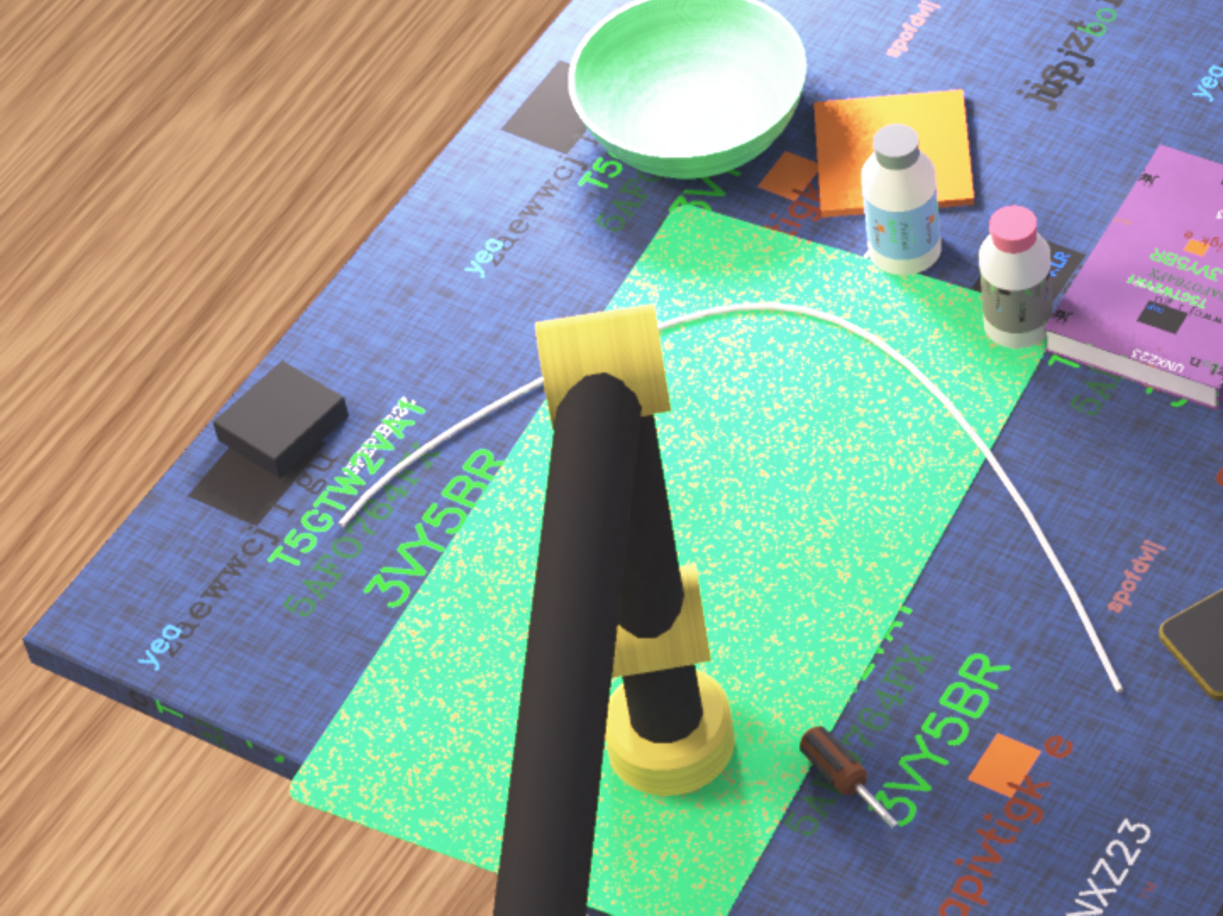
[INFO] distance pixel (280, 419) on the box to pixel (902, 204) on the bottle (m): 0.43
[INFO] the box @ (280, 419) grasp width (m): 0.07
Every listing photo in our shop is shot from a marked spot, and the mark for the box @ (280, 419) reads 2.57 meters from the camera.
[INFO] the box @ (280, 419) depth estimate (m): 2.57
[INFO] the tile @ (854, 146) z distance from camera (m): 2.74
